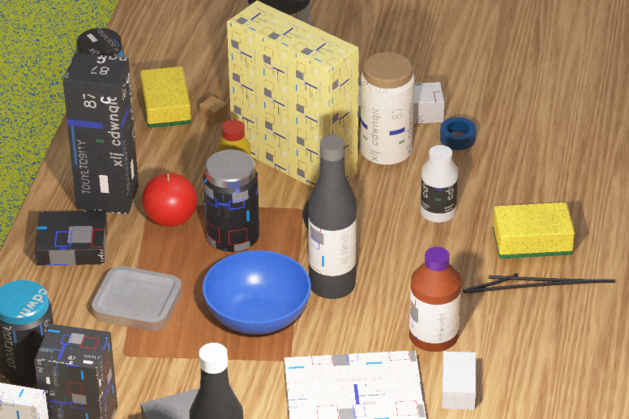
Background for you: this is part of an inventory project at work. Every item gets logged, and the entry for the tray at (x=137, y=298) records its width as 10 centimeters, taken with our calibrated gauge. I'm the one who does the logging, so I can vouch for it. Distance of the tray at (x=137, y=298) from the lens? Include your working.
True size ≈ 10.0 cm, as given
Edges: (98, 291), (175, 305)
Apparent size = √((175 - 98)² + (305 - 291)²) = 78 px
Focal length ≈ 2120 px
Distance from the camera = focal length × true size / apparent size = 2120 × 10.0 / 78 = 271.8 cm
